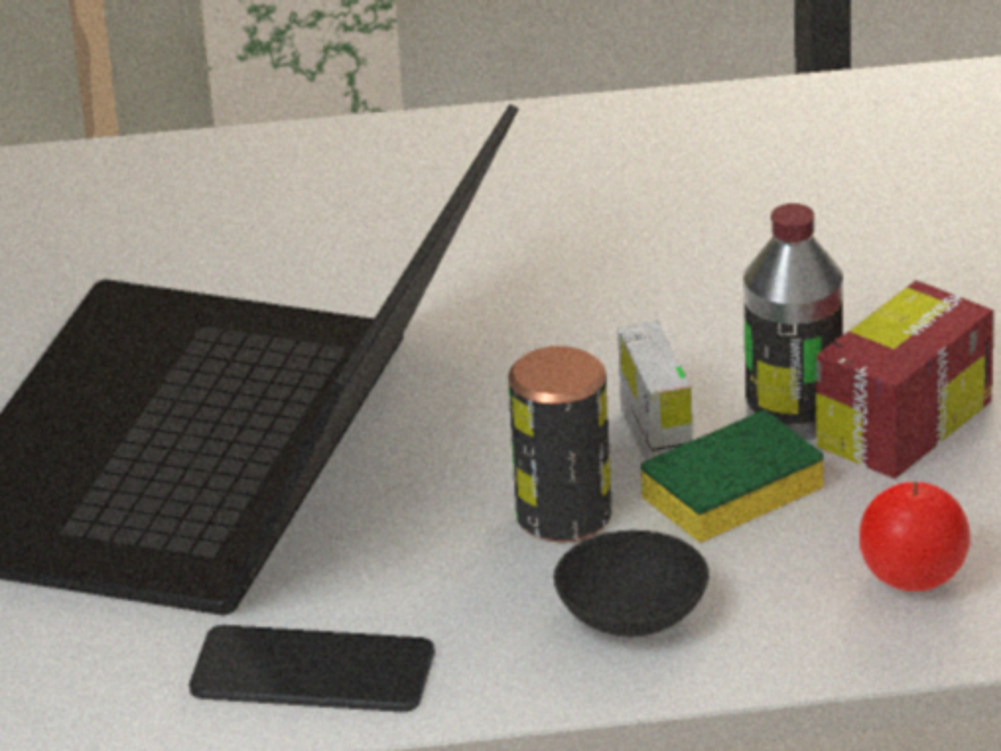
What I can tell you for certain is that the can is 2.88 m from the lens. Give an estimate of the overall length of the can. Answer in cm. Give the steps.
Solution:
Depth = 288.0 cm (given)
Edge pixels: (555, 347), (565, 540)
Span in pixels = √((565 − 555)² + (540 − 347)²) = 193 px
Focal length ≈ 4350 px
Physical span = depth × span in pixels ÷ focal length = 288.0 × 193 ÷ 4350 = 12.8 cm
